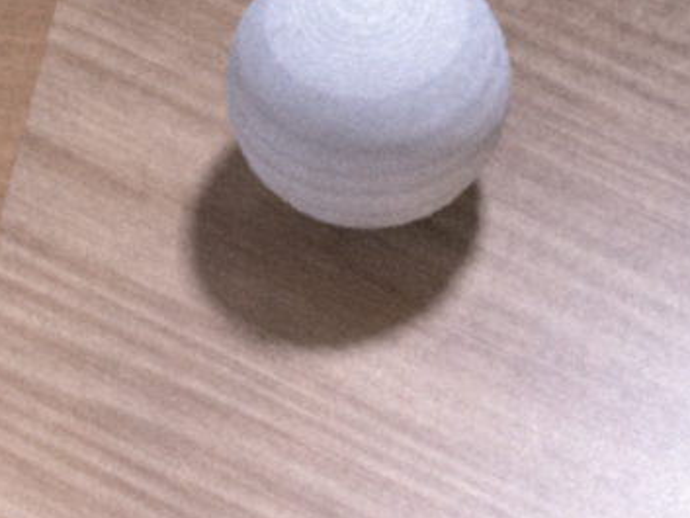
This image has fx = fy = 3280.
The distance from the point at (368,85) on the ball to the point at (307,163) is 20 mm.
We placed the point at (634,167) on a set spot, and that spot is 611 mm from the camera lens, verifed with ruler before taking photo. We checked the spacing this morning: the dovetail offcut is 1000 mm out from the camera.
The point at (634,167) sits 611 mm from the camera.
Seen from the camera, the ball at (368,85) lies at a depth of 565 mm.
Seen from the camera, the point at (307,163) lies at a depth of 573 mm.
